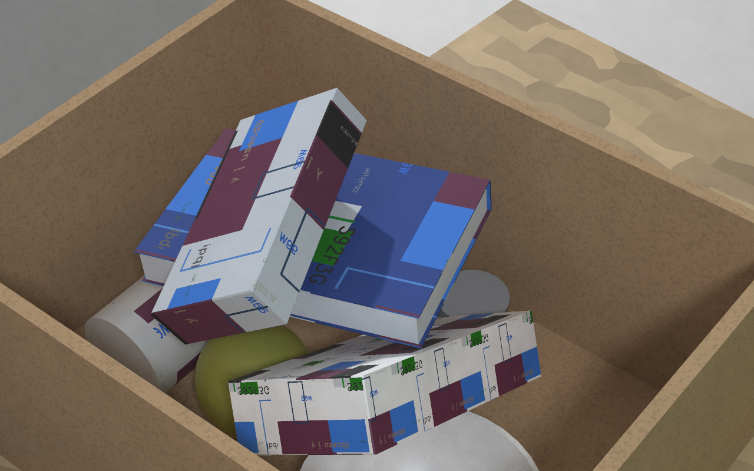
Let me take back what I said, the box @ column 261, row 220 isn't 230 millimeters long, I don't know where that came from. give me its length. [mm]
154 millimeters.
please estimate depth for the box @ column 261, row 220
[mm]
765 millimeters.
